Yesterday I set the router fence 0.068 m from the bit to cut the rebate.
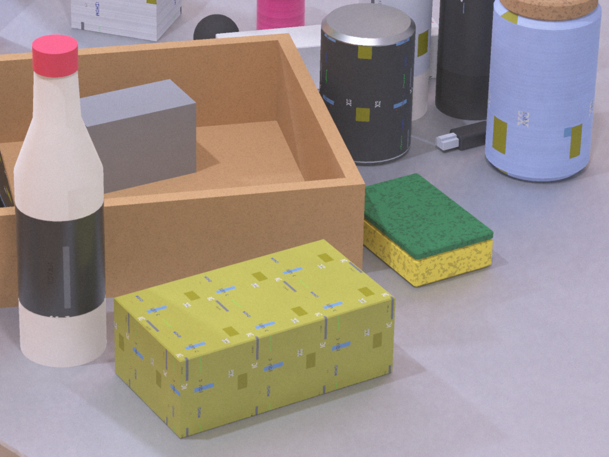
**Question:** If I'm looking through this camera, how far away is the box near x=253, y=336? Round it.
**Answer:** ~1.7 m.

